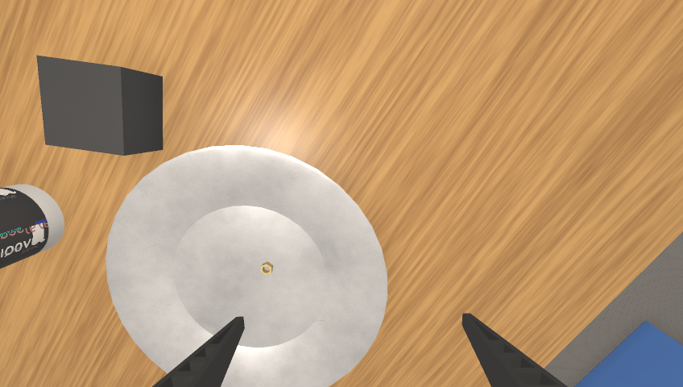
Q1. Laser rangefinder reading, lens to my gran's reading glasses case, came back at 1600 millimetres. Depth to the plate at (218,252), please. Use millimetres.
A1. 276 millimetres.

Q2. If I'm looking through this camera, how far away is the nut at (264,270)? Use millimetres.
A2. 276 millimetres.

